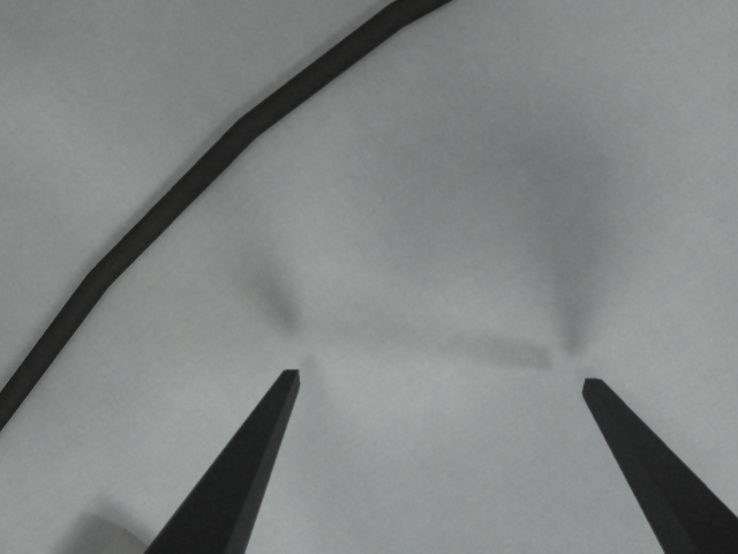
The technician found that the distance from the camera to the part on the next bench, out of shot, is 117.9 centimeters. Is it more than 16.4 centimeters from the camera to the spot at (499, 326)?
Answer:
no
